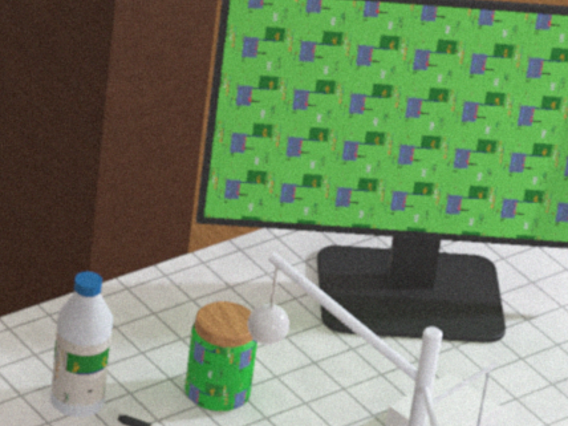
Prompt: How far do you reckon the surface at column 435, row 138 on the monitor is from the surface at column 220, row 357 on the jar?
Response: about 0.38 meters

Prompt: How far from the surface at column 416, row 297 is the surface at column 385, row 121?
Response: about 0.25 meters

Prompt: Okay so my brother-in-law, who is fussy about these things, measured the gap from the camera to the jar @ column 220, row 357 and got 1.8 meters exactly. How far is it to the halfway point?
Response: 0.9 meters

